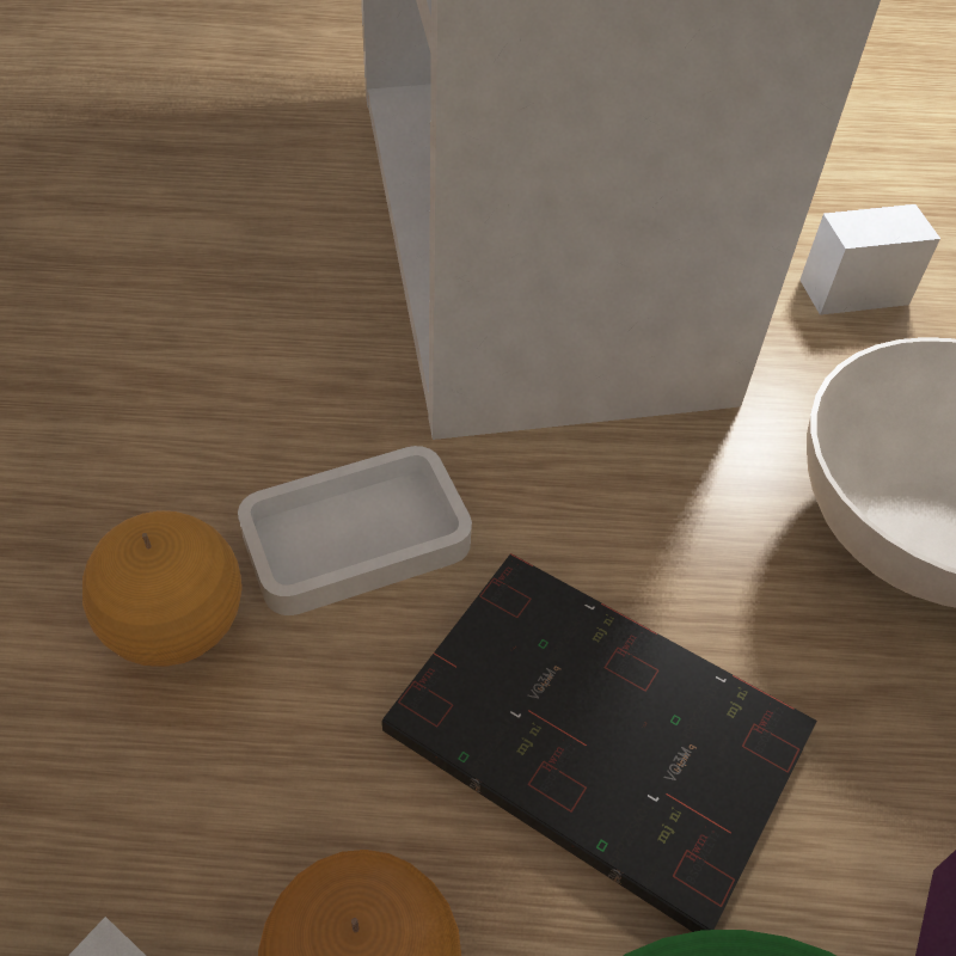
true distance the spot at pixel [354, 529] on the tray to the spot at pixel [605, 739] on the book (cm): 18.8
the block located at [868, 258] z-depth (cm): 70.6
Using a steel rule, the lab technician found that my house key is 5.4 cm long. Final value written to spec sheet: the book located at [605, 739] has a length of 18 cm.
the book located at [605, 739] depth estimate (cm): 52.9
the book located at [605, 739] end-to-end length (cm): 18
